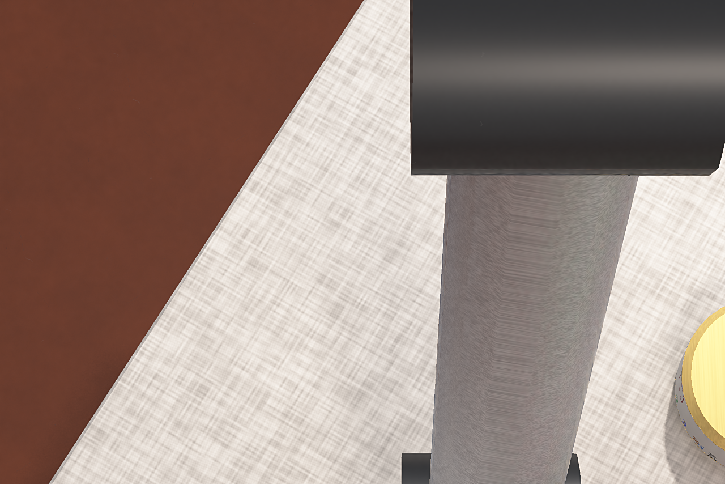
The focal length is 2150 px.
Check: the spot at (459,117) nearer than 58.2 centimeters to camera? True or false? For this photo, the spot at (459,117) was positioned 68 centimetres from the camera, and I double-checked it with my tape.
False
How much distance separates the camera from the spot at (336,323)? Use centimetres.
140.6
